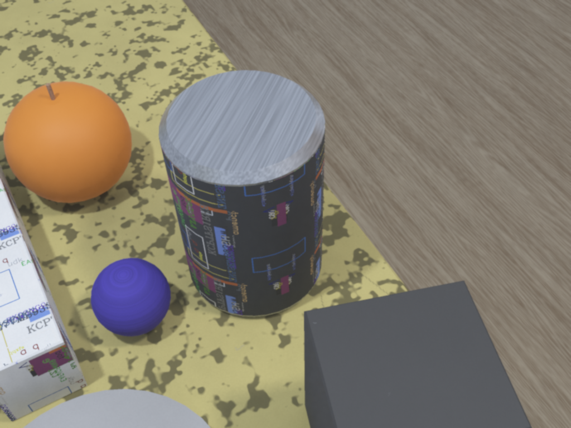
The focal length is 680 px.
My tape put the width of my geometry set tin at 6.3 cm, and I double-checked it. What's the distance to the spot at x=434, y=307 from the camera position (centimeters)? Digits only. 26.1
